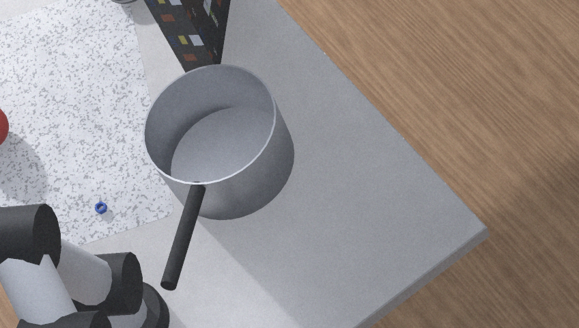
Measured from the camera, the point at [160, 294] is 223 centimeters away.
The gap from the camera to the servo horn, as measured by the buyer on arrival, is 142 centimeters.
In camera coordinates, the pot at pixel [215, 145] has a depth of 233 centimeters.
